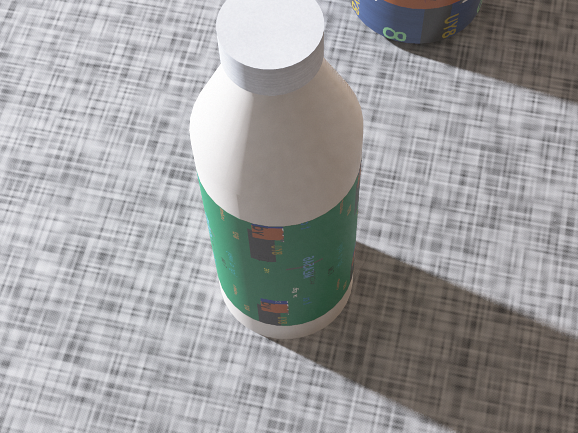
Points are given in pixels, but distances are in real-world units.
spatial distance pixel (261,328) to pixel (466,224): 3.9 inches.
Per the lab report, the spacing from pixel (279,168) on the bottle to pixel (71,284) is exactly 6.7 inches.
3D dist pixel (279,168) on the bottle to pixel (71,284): 6.7 inches.
